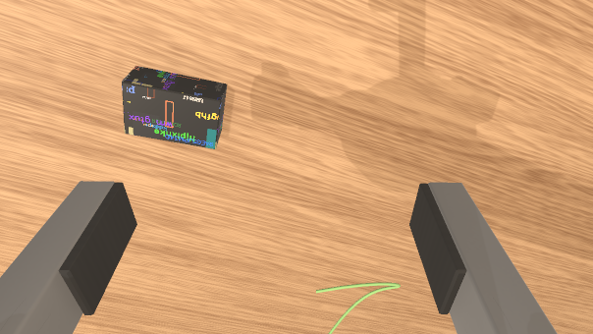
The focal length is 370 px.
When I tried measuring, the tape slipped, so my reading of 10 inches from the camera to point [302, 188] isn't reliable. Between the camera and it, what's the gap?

Approximately 13 inches.

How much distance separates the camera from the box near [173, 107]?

I'd estimate 9.8 inches.

